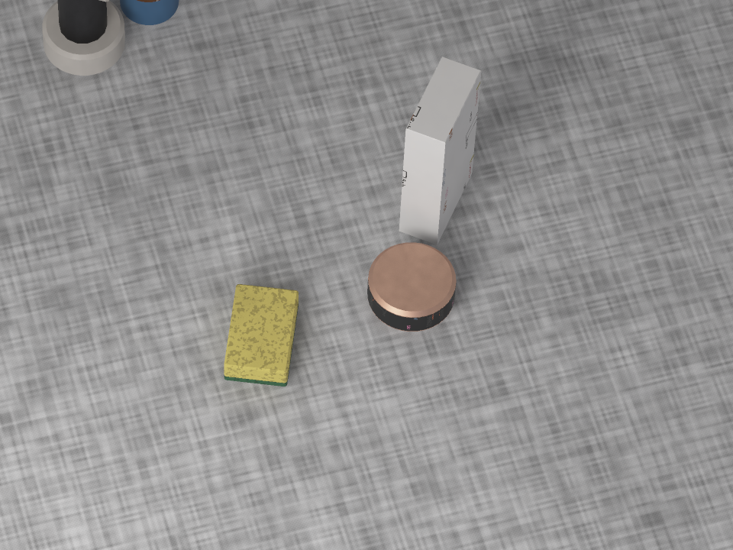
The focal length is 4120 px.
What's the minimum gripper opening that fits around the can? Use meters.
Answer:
In reality, the can is 0.08 m wide.
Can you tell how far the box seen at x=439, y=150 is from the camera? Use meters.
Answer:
The camera is separated from the box seen at x=439, y=150 by 3.9 m.
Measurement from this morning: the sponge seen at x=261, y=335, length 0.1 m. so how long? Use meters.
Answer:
Along its longest axis, the sponge seen at x=261, y=335 measures 0.1 m.
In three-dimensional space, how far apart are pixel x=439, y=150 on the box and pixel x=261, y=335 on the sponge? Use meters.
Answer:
Going straight from pixel x=439, y=150 on the box to pixel x=261, y=335 on the sponge covers 0.26 m.
